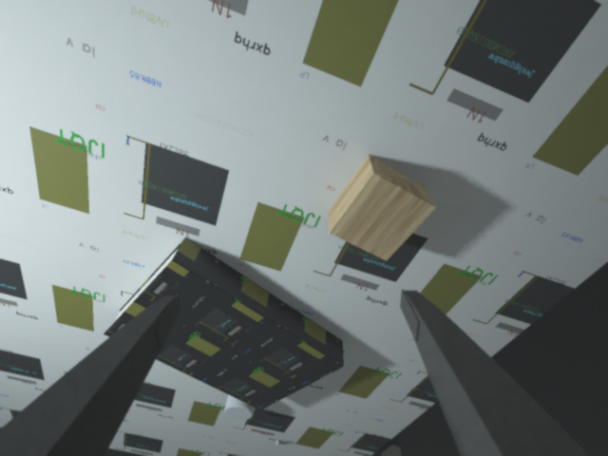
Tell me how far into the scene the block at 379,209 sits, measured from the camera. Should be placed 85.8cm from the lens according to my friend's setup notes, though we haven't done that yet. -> Approximately 22.4cm.
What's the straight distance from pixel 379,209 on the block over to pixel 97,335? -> Approximately 36.1cm.
